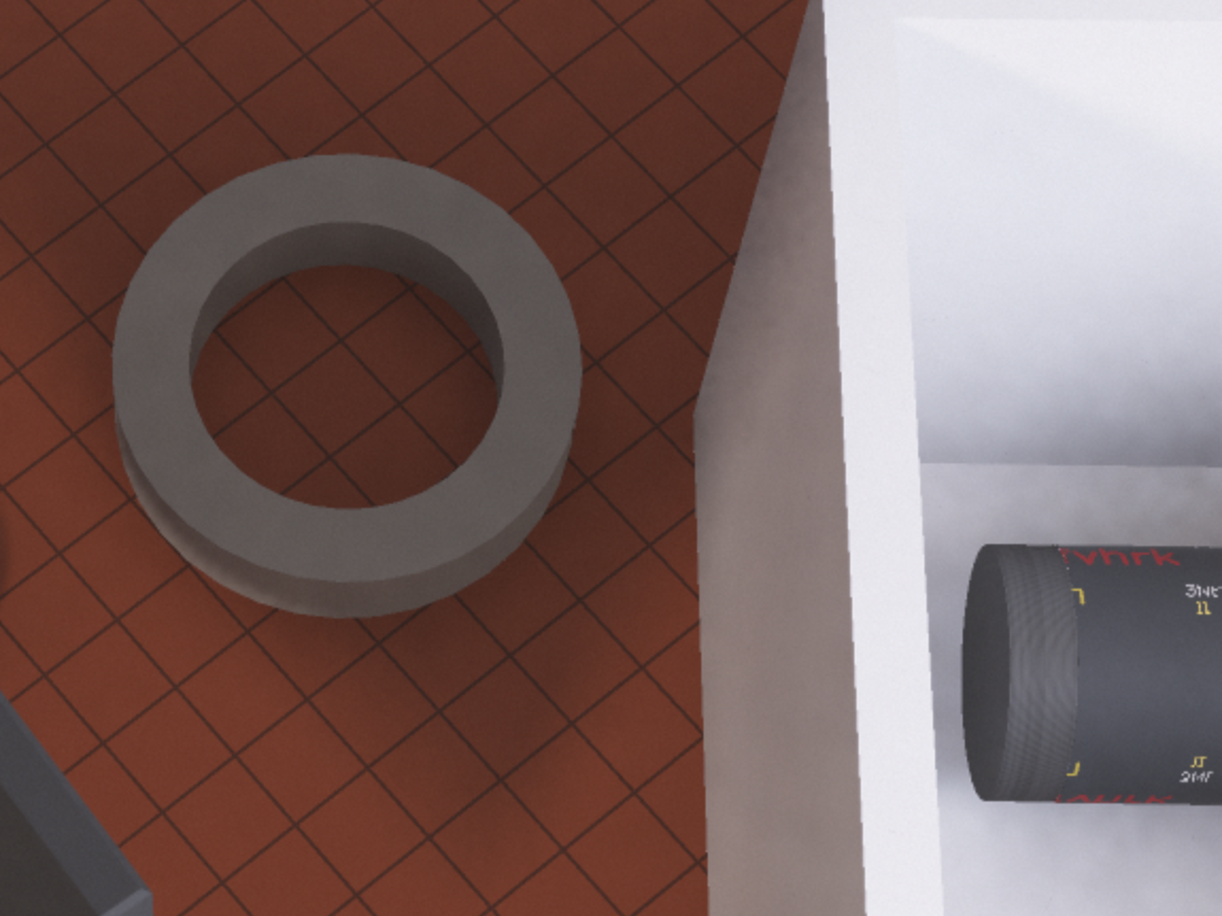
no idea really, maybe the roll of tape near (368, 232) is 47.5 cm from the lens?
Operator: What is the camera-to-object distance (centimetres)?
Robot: ~96 cm
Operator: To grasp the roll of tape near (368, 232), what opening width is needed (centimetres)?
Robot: ~11.2 cm
